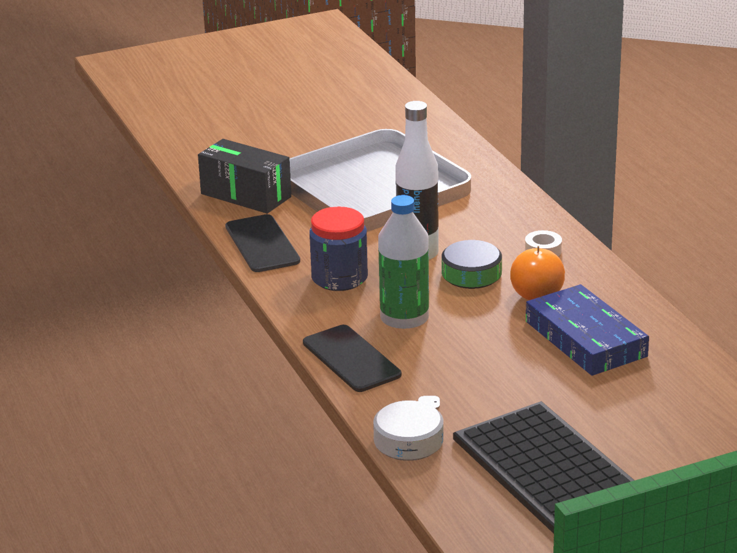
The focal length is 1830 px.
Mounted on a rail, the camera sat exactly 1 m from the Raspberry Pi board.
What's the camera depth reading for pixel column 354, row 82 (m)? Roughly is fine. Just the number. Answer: 3.2
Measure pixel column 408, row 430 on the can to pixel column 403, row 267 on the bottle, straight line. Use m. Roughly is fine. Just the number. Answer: 0.3
